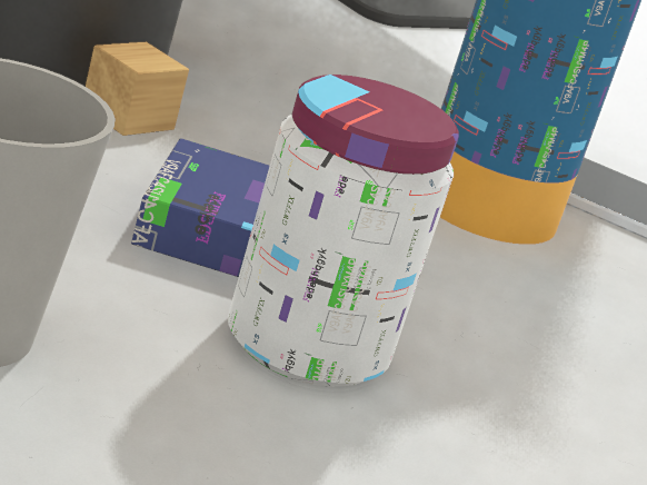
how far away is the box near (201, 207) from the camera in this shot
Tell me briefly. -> About 77.7cm.
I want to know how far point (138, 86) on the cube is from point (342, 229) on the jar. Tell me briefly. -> My estimate is 26cm.
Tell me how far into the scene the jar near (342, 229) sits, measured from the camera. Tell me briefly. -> Roughly 66.9cm from the viewpoint.
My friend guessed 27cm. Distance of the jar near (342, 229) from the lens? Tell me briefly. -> Roughly 66.9cm from the viewpoint.
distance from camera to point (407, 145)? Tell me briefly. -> Point (407, 145) sits about 65.8cm away.
